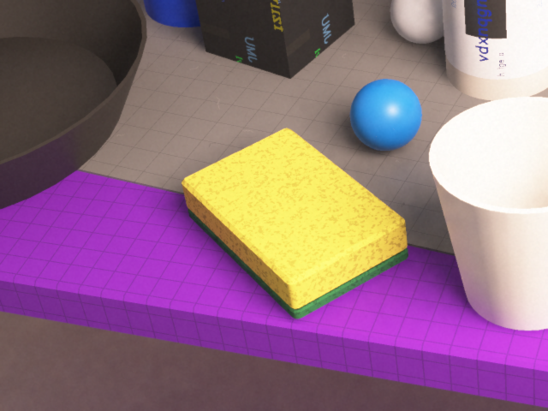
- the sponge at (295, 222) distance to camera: 63.9 cm
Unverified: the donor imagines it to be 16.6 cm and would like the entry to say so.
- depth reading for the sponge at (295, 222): 63.9 cm
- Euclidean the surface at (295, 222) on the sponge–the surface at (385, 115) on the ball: 9.1 cm
